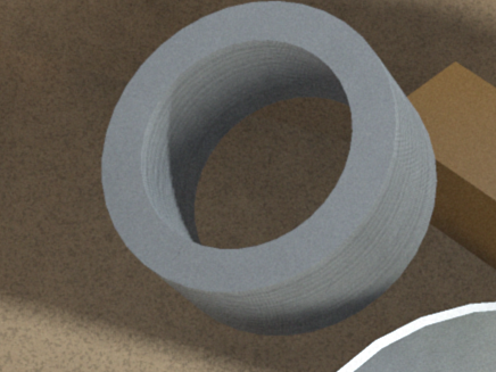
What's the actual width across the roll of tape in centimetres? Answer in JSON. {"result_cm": 11.5}
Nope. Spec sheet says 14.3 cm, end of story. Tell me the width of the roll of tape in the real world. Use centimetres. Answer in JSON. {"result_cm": 14.3}
